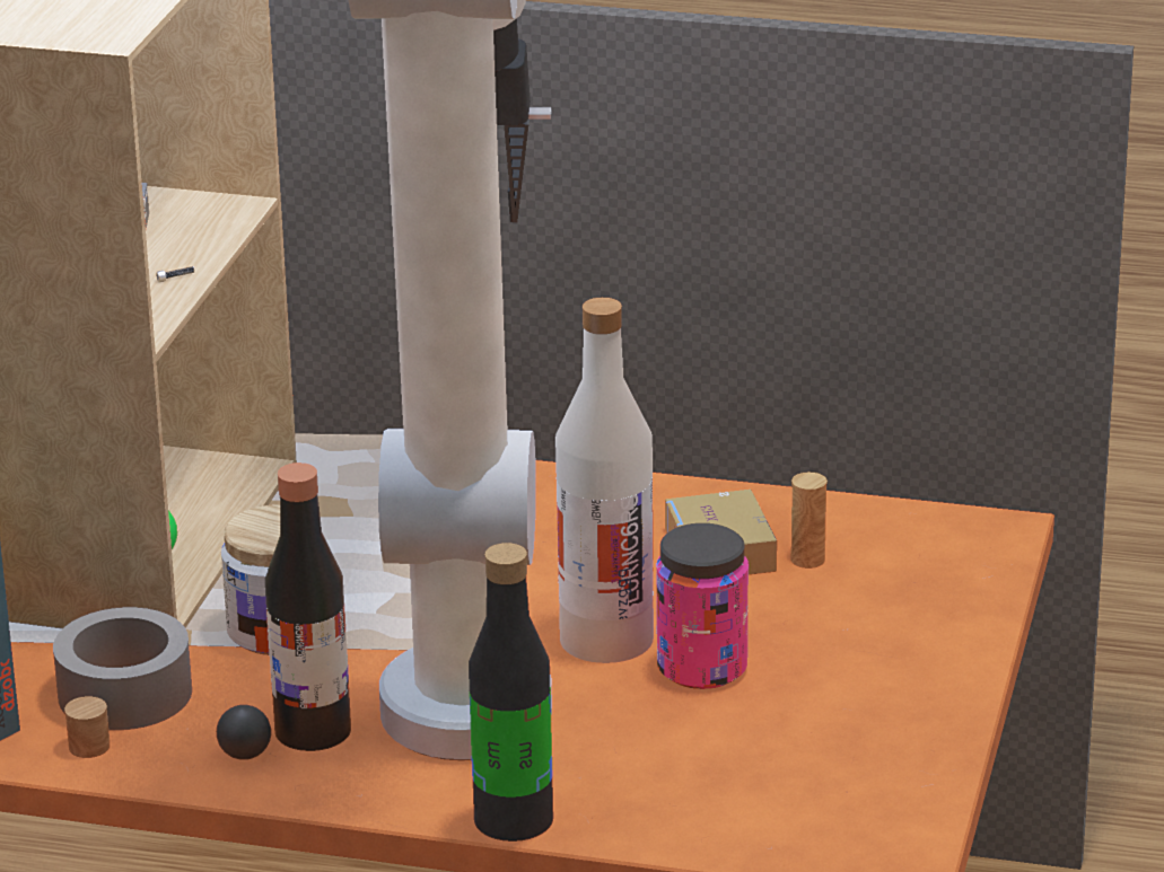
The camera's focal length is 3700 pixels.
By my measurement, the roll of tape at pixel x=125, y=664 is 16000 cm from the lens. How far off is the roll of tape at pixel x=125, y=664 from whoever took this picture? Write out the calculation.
16000 cm can't be right, so I'll go by the picture.
Real span ~ 10.5 cm
Edge pixels: (56, 674), (190, 663)
Apparent span = sqrt((190 - 56)**2 + (674 - 663)**2) = 134 px
Distance from the camera = focal length * real span / apparent span = 3700 * 10.5 / 134 = 289.9 cm
